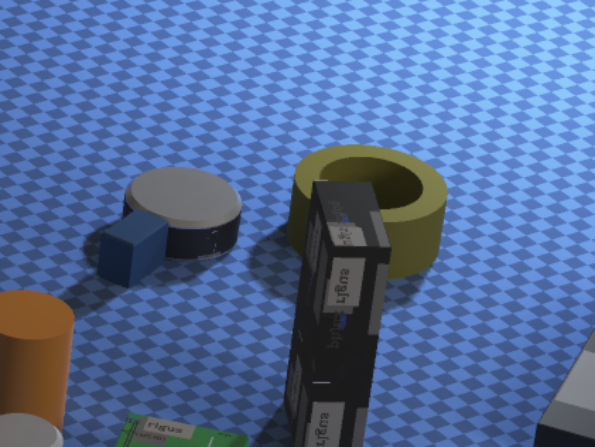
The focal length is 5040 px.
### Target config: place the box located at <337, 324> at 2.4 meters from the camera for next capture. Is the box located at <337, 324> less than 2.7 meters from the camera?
No.

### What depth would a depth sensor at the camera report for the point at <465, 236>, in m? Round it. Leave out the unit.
3.7

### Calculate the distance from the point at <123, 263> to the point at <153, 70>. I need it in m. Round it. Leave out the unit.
0.3

